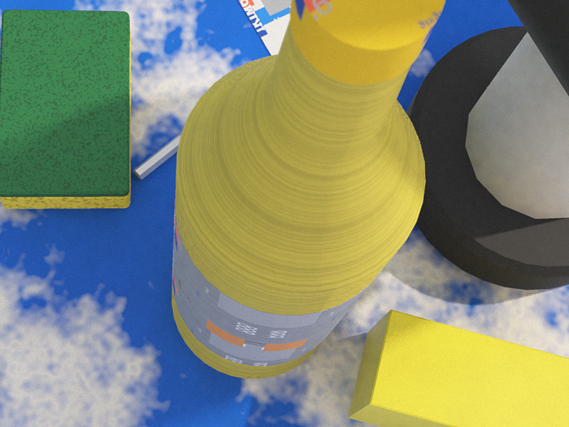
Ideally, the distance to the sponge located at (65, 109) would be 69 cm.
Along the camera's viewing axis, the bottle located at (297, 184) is 28 cm out.
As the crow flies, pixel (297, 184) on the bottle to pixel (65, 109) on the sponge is 24 cm.
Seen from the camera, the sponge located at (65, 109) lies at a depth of 49 cm.
